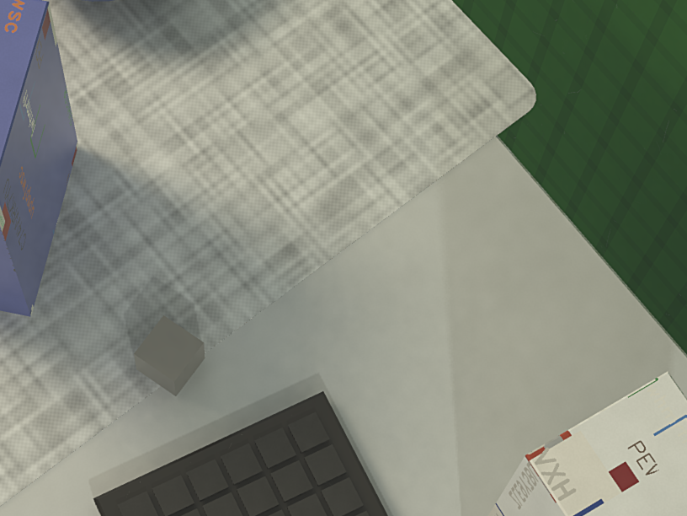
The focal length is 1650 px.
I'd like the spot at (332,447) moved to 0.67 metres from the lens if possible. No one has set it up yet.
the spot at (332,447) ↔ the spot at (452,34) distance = 0.26 metres
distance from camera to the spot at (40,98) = 0.792 metres
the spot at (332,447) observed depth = 0.84 metres
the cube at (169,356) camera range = 0.843 metres
